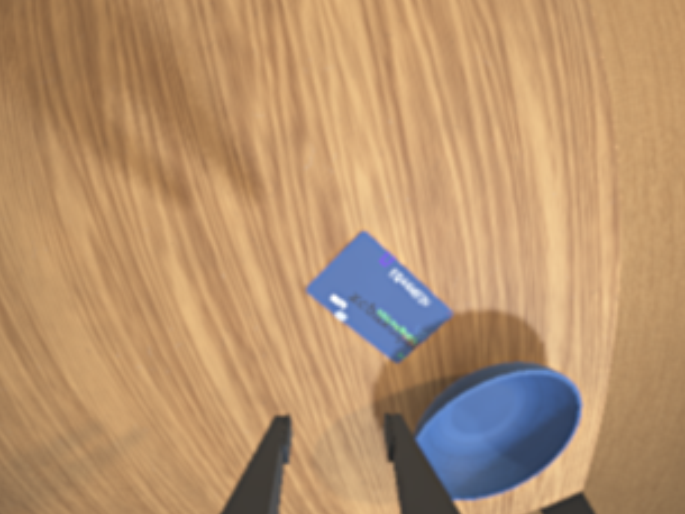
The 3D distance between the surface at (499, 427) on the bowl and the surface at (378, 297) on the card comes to 17 cm.
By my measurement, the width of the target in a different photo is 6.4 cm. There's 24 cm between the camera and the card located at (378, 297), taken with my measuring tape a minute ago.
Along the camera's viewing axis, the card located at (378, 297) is 24 cm out.
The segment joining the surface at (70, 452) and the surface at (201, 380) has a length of 21 cm.
